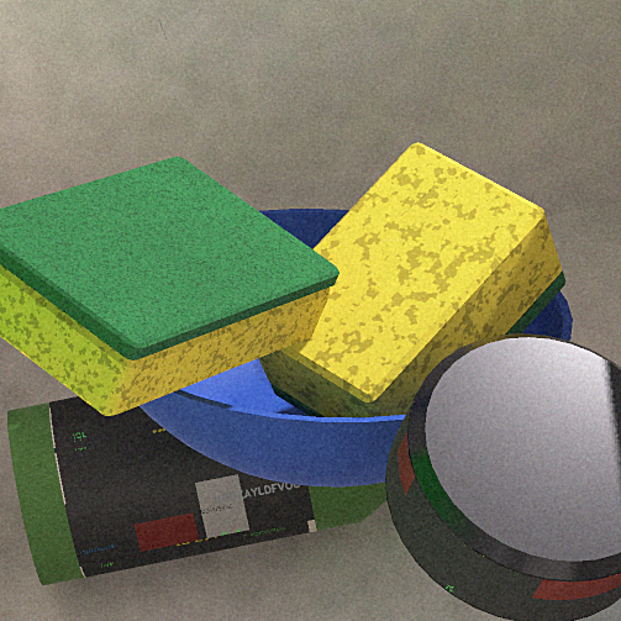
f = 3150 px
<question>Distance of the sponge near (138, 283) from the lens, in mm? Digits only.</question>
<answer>924</answer>
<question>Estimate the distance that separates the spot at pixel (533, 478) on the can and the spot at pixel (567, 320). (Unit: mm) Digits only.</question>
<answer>122</answer>
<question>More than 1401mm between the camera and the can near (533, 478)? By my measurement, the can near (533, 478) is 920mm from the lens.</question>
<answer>no</answer>
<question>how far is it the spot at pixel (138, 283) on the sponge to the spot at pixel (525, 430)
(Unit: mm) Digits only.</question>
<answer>122</answer>
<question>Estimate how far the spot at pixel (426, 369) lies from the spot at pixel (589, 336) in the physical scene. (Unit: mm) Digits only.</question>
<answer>195</answer>
